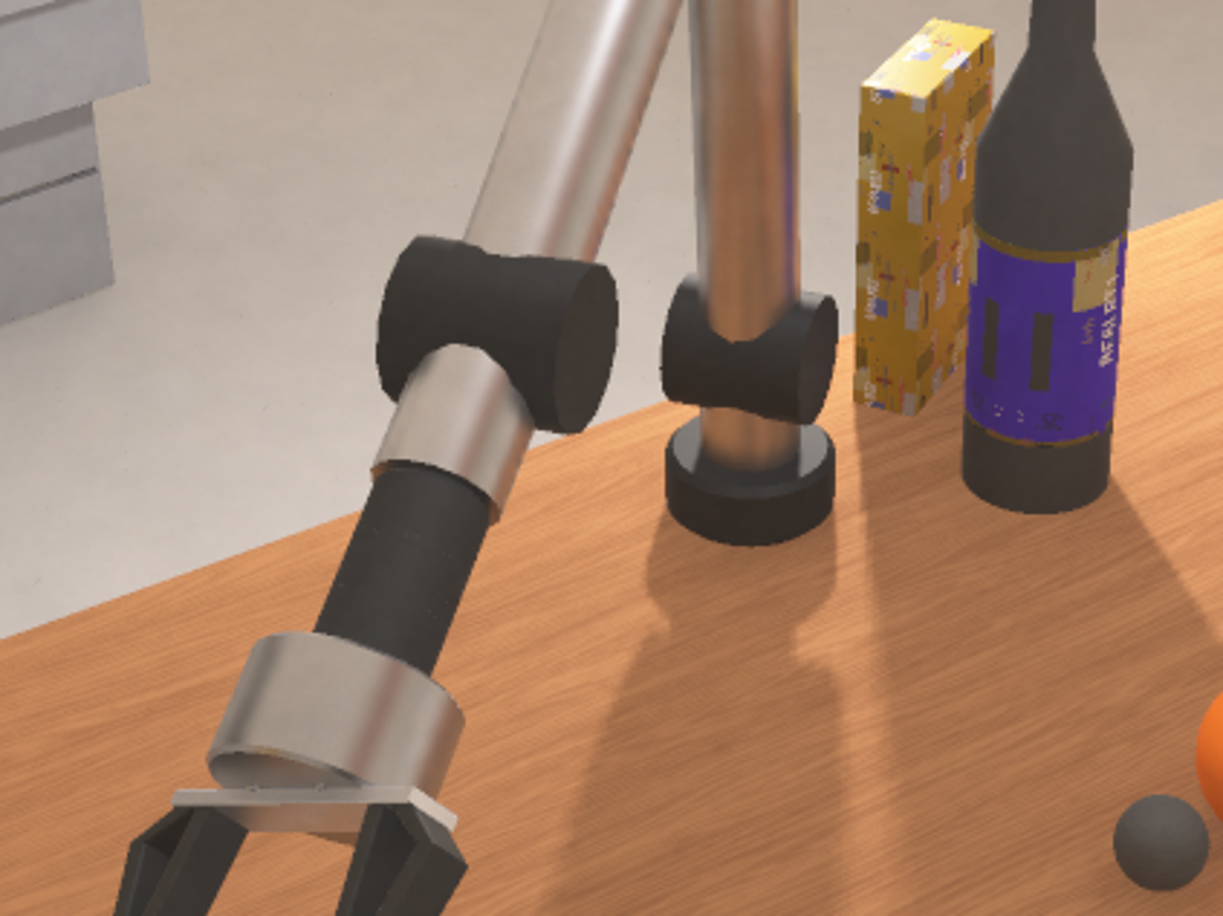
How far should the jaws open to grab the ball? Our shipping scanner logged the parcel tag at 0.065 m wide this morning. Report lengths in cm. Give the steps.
Depth ≈ 116.3 cm
Edge pixels: (1114, 843), (1207, 843)
Span in pixels = 1207 - 1114 = 93 px
Focal length ≈ 2840 px
Actual span = depth * span in pixels / focal length = 116.3 * 93 / 2840 = 3.8 cm
